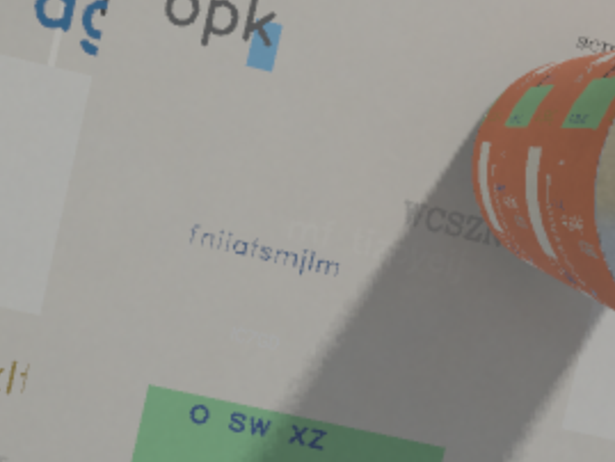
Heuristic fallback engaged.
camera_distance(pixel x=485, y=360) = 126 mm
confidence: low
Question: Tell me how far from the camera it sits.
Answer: 334 mm

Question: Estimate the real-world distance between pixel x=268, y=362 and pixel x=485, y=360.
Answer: 55 mm

